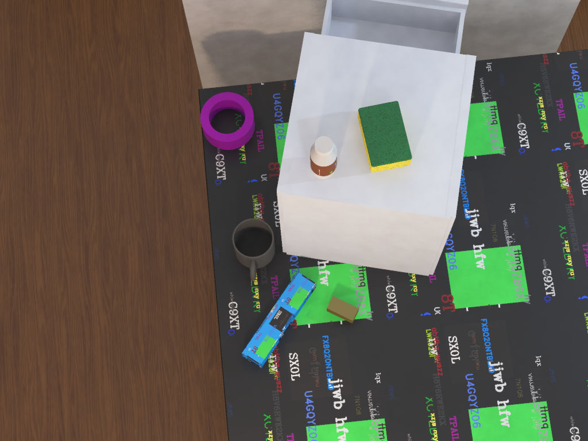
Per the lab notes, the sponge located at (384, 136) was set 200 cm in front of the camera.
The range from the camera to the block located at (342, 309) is 233 cm.
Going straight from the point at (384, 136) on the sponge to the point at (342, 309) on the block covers 47 cm.
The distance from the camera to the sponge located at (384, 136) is 200 cm.
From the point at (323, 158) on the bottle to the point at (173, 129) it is 152 cm.
